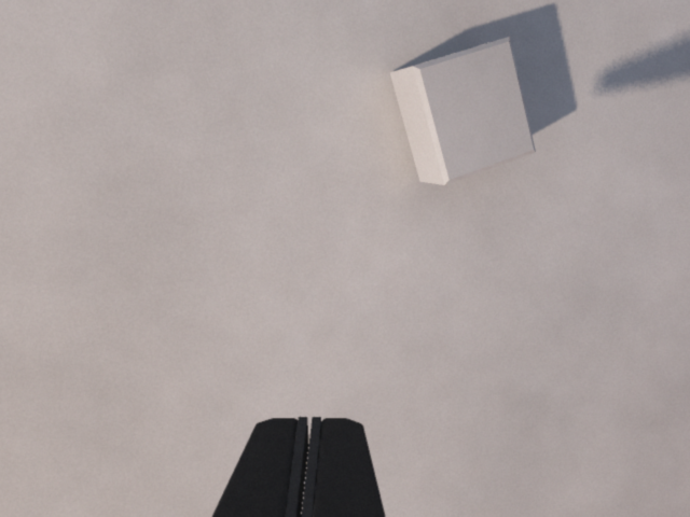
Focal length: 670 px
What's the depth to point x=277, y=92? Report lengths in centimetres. 20.2 centimeters.
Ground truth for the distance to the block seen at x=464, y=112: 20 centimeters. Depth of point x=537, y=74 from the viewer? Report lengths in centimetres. 22.9 centimeters.
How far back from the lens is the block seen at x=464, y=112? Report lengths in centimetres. 20 centimeters.
